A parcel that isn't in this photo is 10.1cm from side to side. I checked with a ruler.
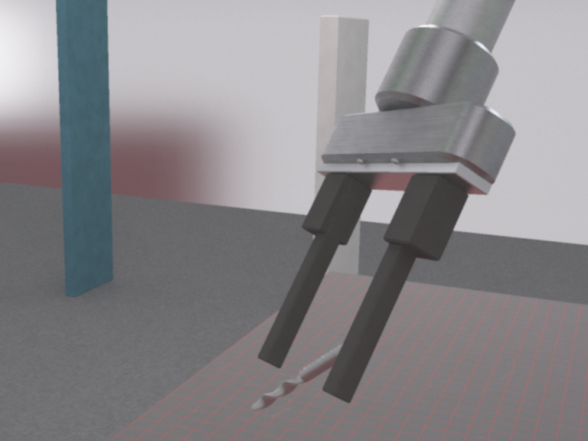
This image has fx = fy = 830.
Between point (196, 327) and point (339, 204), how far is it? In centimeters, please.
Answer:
It's about 294.5cm.
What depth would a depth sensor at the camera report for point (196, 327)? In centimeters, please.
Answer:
335.4cm from the camera.
